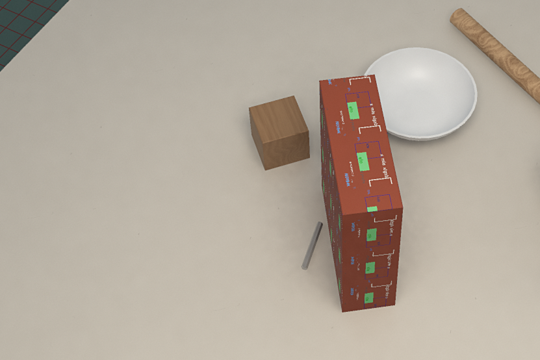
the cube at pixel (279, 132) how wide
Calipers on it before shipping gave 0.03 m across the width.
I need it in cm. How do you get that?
Actual span ≈ 3.0 cm (given)
So the width is 3.0 cm.
